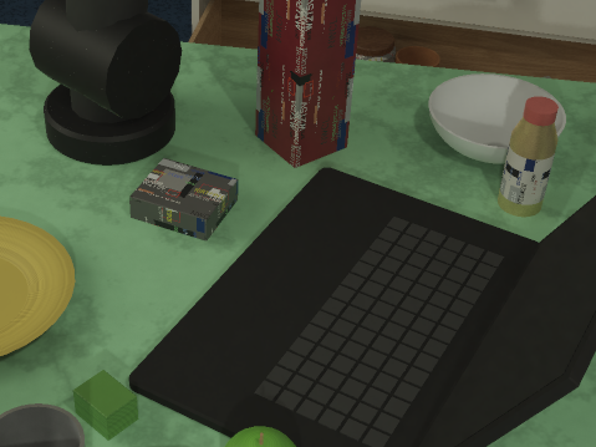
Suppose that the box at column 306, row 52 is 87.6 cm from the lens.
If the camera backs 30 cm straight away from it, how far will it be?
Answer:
That would be 117.6 cm.
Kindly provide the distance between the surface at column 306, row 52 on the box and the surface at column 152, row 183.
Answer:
I get 16.2 cm.
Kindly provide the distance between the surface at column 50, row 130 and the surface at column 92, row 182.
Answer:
6.5 cm
